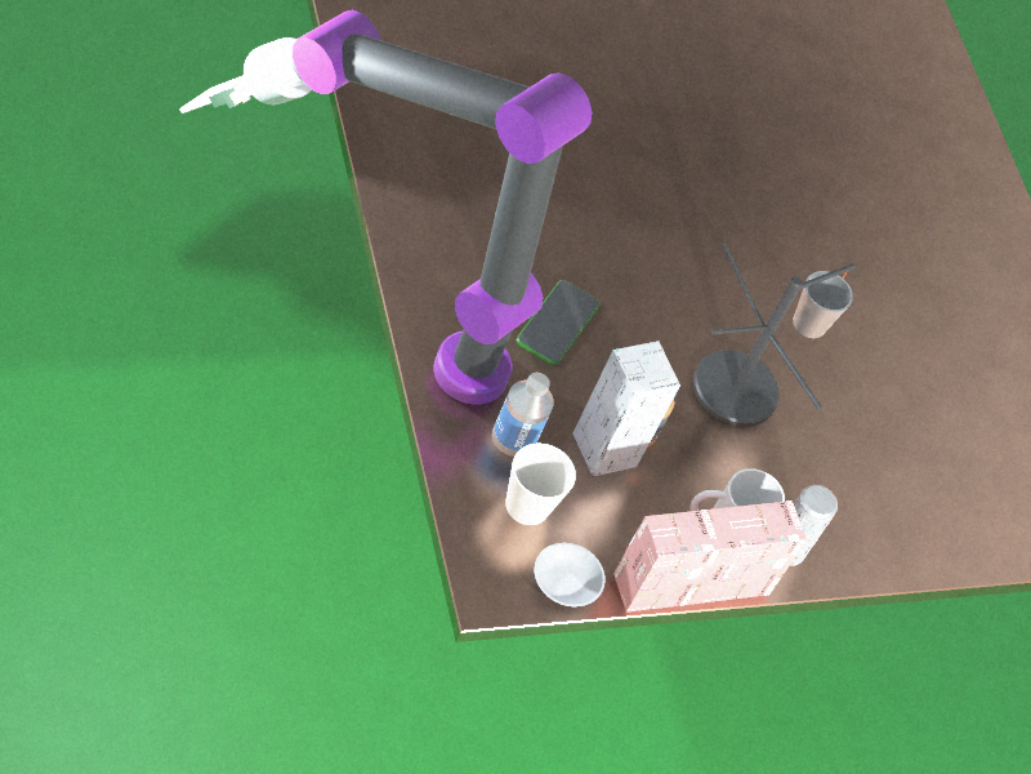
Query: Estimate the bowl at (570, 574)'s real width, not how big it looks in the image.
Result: 0.09 m
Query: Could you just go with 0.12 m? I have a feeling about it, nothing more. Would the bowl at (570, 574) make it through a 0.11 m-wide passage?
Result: Yes
